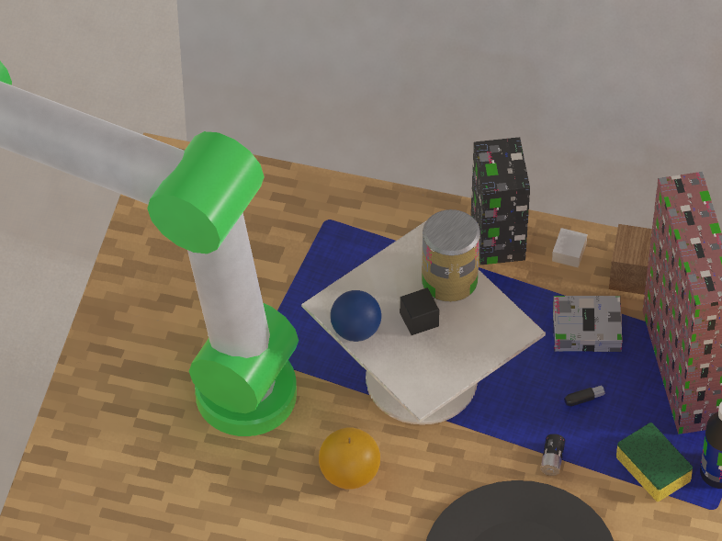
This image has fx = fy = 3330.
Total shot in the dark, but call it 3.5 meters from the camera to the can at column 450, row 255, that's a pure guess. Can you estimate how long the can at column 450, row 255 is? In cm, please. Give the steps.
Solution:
Distance ~ 433.2 cm
Opposite edges: (449, 301), (452, 210)
Size in pixels = sqrt((452 - 449)**2 + (301 - 210)**2) = 91 px
Physical size = distance * size in pixels / focal length = 433.2 * 91 / 3330 = 11.8 cm
